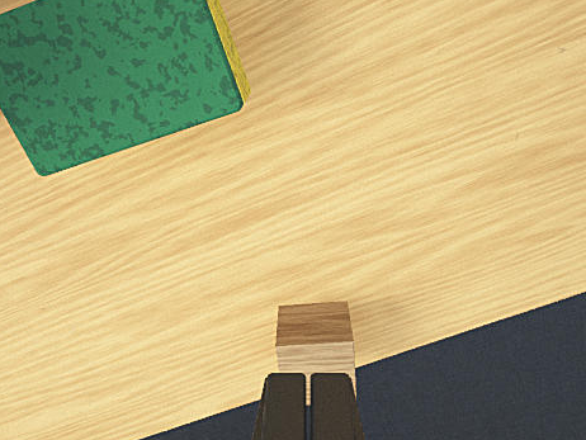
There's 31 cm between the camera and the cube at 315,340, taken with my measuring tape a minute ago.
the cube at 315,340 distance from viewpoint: 31 cm
